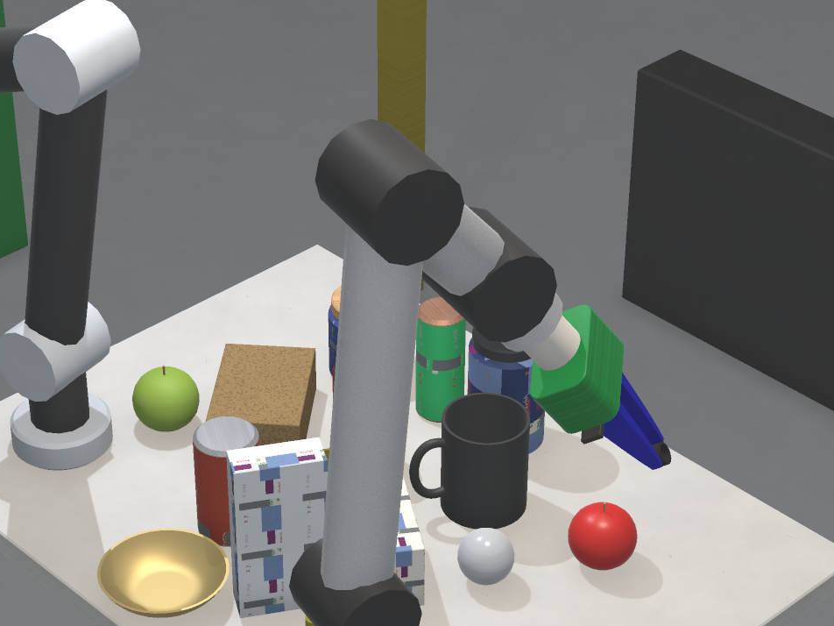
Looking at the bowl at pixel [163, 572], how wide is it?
It's about 0.4 ft across.
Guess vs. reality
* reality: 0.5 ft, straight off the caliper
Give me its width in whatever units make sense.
0.5 ft
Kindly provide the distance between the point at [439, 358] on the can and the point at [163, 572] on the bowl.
It comes to 1.5 ft.
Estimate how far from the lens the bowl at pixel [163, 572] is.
9.2 ft from the camera.
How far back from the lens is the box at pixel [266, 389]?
9.8 ft from the camera.
